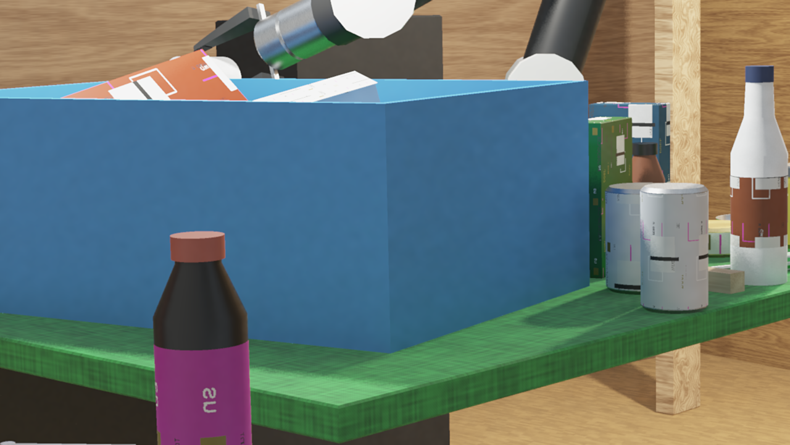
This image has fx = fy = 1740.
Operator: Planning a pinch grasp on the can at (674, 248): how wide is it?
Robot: I'd put it at 6 centimeters.
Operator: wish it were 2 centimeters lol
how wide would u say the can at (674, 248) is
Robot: I'd say 6 centimeters.
